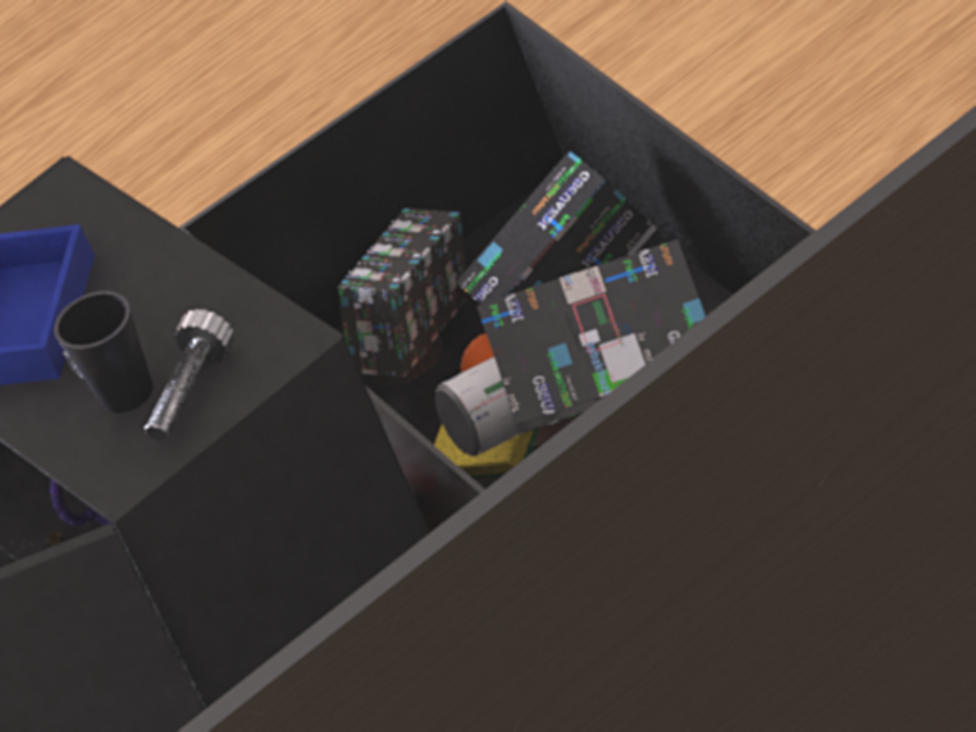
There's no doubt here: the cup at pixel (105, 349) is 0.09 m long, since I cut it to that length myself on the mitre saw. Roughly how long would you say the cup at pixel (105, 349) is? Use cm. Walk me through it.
Real size: about 9.0 cm (given)
There's nothing to calculate: the length is 9.0 cm.
